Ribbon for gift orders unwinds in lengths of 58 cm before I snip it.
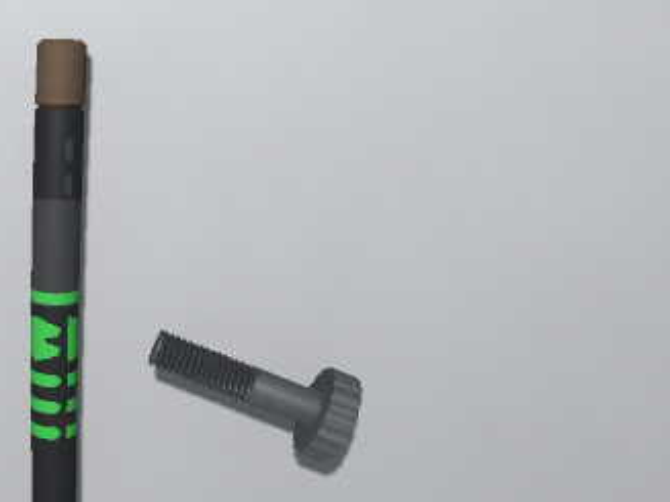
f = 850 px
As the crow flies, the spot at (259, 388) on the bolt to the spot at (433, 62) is 8 cm.
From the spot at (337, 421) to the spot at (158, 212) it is 6 cm.
